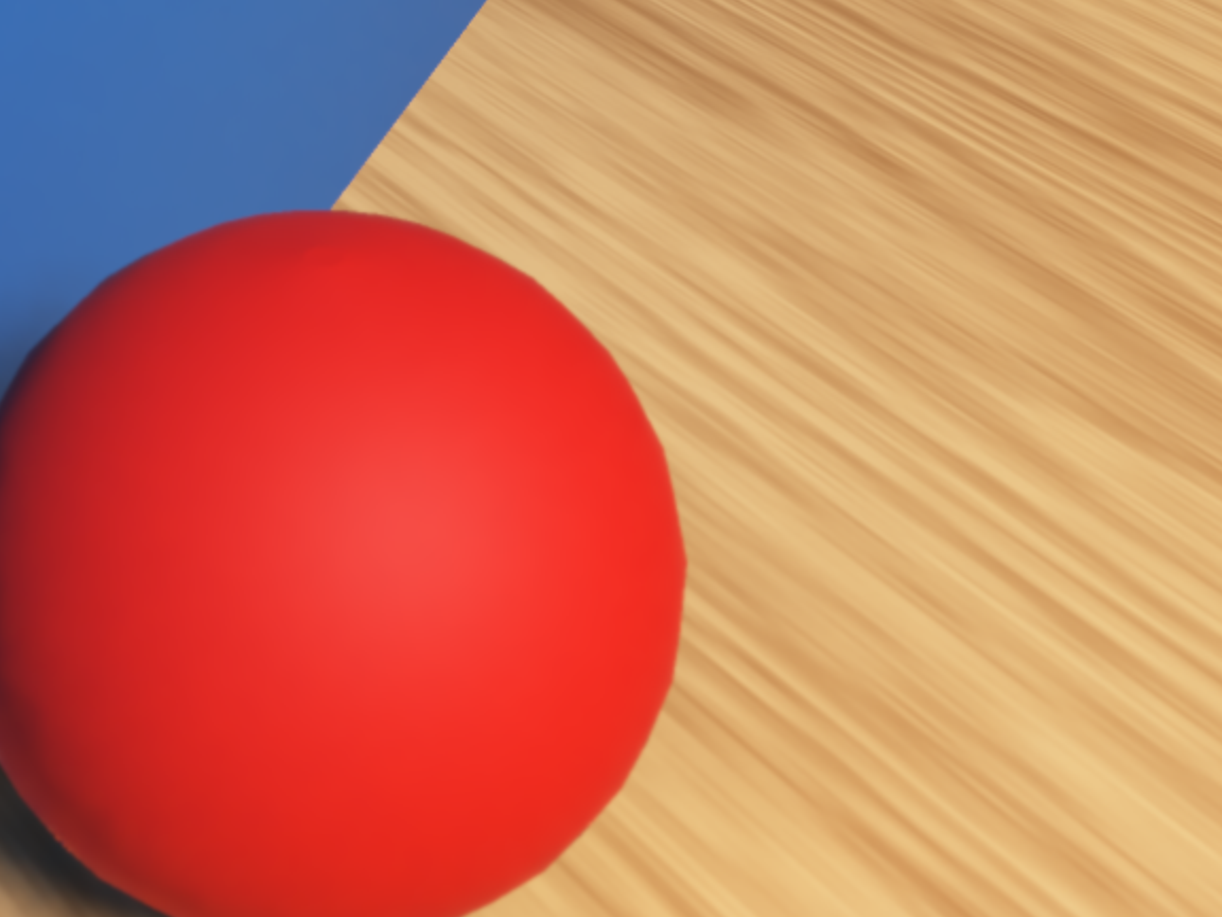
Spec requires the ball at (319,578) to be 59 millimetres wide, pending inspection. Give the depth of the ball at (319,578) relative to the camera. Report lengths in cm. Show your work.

Physical span ≈ 4.7 cm
Endpoints: (58, 840), (577, 320)
Apparent span = √((577 − 58)² + (840 − 320)²) = 735 px
Focal length ≈ 2730 px
Depth = focal length × physical span ÷ apparent span = 2730 × 4.7 ÷ 735 = 17.5 cm
